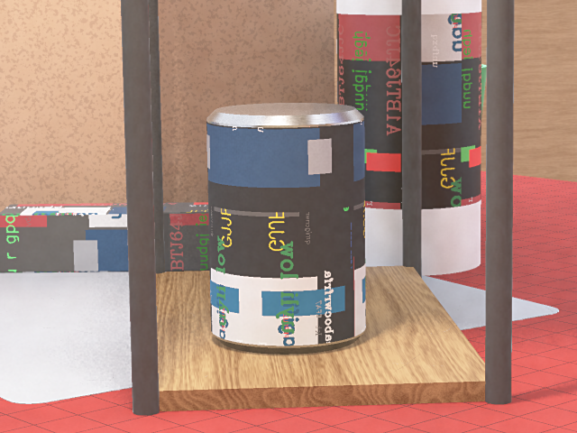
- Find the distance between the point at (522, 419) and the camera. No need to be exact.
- approximately 68 cm
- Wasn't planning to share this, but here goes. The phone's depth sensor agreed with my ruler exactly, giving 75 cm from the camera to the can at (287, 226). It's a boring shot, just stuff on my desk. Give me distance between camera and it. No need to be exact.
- 75 cm
